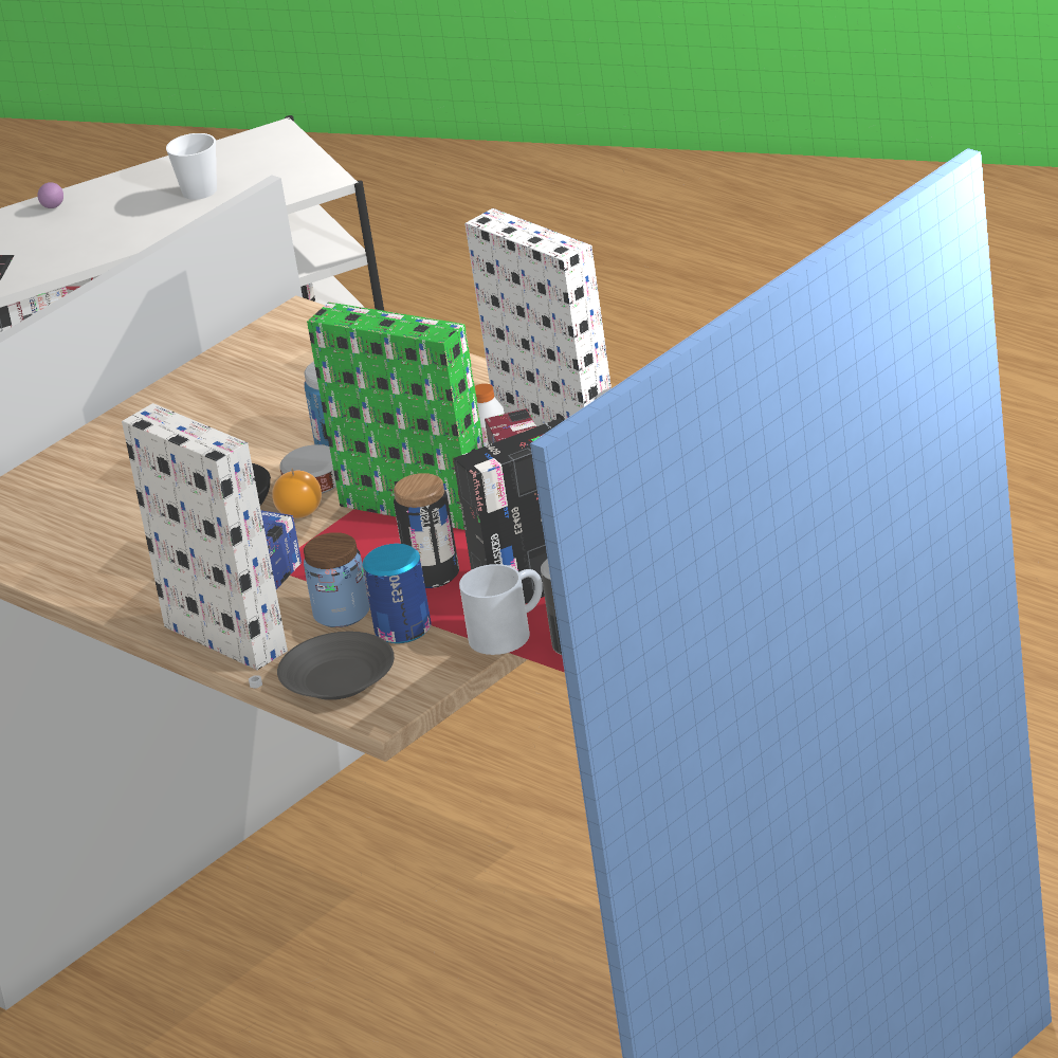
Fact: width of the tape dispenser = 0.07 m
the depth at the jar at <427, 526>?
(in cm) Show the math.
True span ≈ 7.0 cm
Edges: (399, 535), (452, 526)
Span in pixels = √((452 - 399)² + (535 - 526)²) = 54 px
Focal length ≈ 4170 px
Depth = focal length × true span / span in pixels = 4170 × 7.0 / 54 = 540.6 cm
